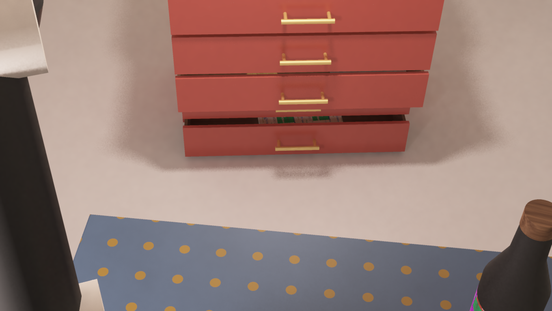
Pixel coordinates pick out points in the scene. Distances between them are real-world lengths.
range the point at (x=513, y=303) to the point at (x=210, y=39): 45.8 inches
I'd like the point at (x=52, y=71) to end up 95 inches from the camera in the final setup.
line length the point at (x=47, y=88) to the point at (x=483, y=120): 49.2 inches
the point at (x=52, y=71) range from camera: 91.6 inches
